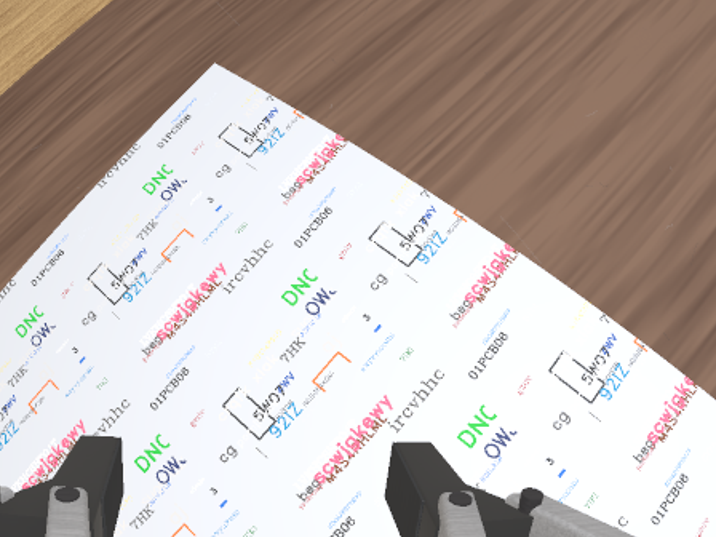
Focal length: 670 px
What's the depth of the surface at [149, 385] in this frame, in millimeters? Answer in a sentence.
Measured from the camera, the surface at [149, 385] is 239 mm away.
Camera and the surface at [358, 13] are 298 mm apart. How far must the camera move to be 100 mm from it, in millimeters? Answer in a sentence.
Going by the figure you gave, it's 198 mm.
